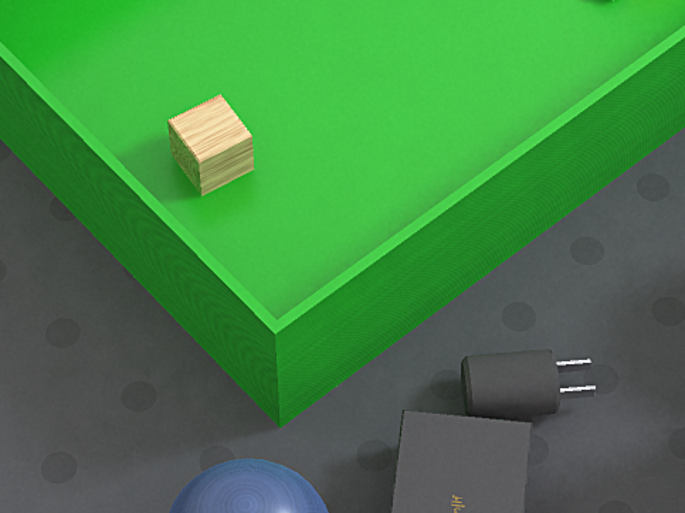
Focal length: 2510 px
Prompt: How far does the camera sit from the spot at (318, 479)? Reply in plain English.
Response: Maybe 102.3 centimetres.

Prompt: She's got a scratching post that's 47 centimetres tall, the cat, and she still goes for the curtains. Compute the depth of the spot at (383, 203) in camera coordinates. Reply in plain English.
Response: That's 109.4 centimetres.

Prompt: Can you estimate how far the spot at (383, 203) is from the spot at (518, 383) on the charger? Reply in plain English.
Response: Straight line: 11.8 centimetres.

